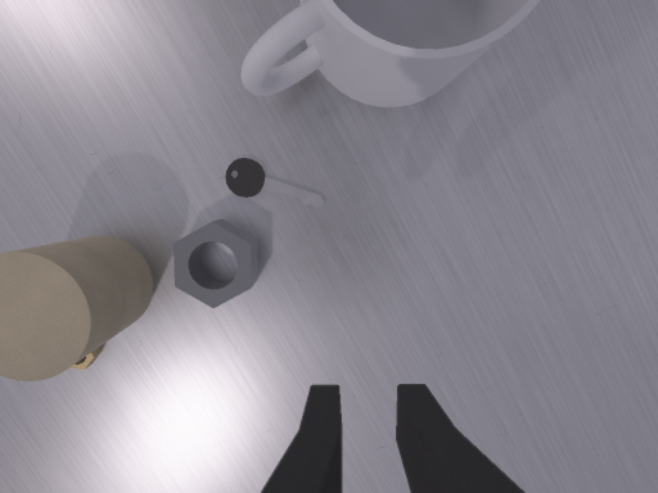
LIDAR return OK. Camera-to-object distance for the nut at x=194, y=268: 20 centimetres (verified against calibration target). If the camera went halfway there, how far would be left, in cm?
10 centimetres
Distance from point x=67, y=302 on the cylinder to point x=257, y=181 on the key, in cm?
approximately 10 centimetres
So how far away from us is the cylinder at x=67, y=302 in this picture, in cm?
approximately 15.4 centimetres
